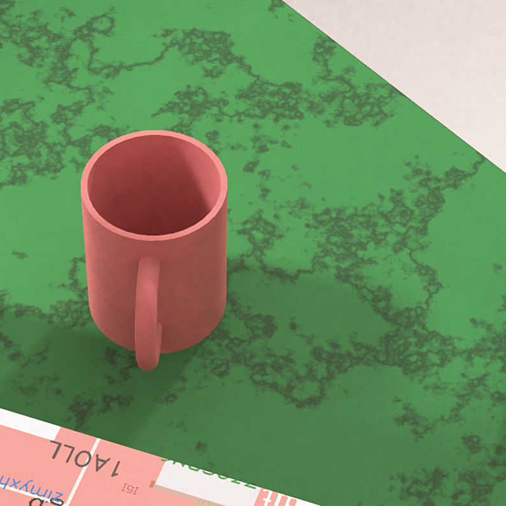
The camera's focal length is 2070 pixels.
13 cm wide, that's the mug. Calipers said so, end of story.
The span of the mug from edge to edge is 13 cm.
